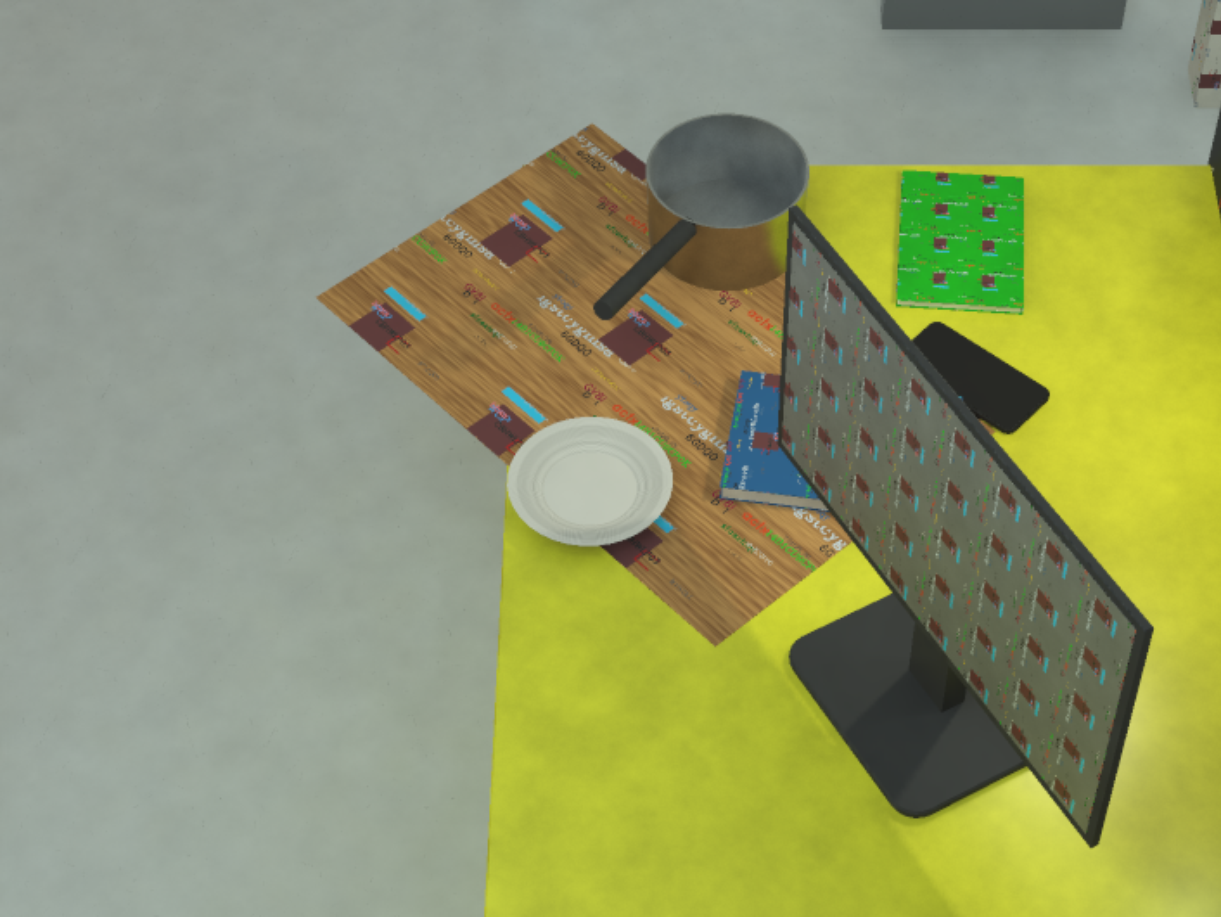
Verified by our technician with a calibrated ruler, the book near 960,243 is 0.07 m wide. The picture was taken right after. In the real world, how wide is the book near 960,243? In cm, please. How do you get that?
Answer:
Real size ≈ 7.0 cm (from the question)
So the width is 7.0 cm.
